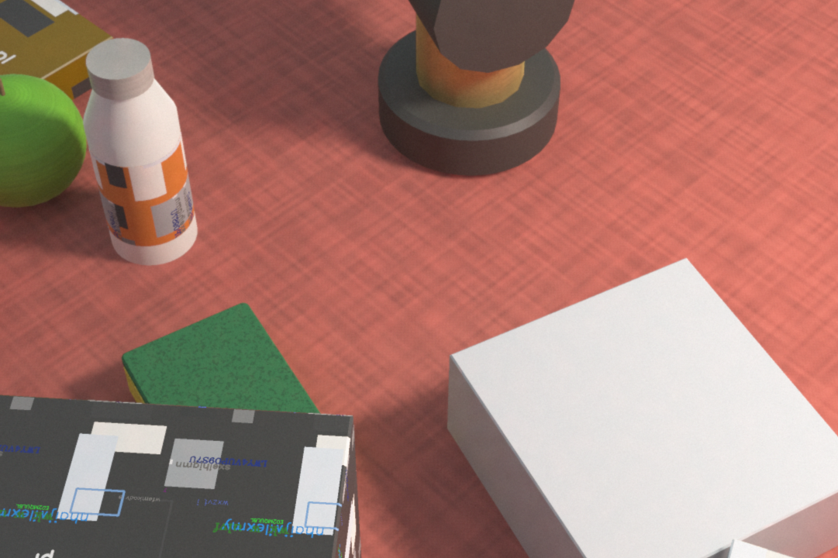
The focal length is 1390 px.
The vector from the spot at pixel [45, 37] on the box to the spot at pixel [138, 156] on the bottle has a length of 18 cm.
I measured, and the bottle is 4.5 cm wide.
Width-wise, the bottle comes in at 4.5 cm.
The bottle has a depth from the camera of 68.2 cm.
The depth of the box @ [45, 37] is 82 cm.
